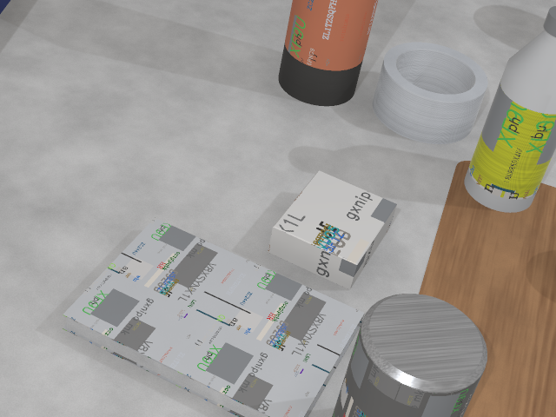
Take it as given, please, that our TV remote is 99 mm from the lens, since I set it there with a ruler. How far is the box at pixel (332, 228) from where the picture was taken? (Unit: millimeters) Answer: 732 mm.
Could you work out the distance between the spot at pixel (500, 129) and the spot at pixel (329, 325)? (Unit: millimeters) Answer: 234 mm.
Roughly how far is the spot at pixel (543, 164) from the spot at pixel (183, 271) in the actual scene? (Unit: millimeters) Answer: 319 mm.
